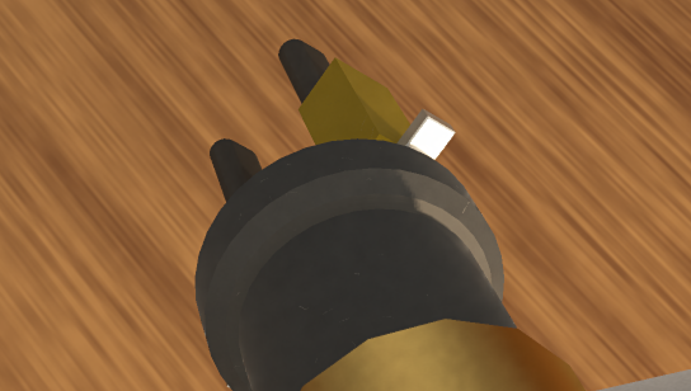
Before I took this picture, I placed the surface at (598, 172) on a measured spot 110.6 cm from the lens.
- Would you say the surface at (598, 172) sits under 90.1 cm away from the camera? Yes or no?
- No.
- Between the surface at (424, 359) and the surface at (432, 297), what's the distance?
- 4.6 cm.
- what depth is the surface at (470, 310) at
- 49.4 cm.
